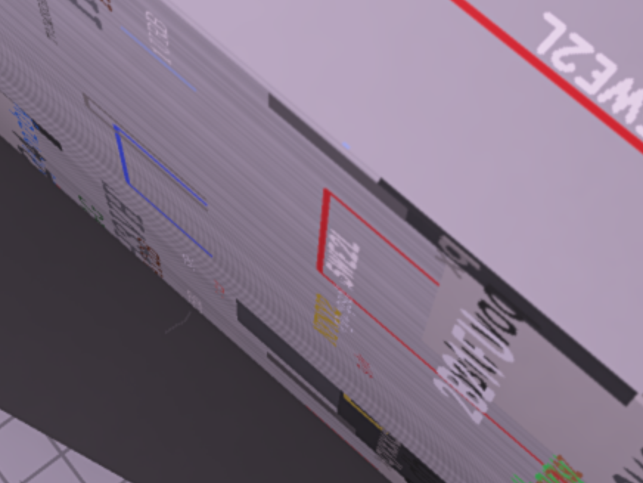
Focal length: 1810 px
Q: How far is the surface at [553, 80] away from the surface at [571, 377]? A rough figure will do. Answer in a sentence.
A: The straight-line distance between the surface at [553, 80] and the surface at [571, 377] is 5 centimeters.
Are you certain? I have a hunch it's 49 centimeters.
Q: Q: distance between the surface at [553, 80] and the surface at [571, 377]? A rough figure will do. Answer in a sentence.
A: The segment joining the surface at [553, 80] and the surface at [571, 377] has a length of 5 centimeters.
